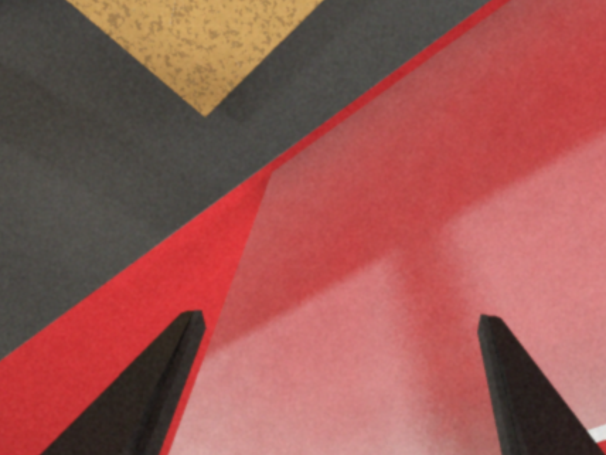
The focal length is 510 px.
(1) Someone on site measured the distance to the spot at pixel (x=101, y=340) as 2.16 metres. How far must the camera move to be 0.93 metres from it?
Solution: 1.23 metres
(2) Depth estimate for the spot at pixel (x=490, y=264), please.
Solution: Approx. 0.62 metres
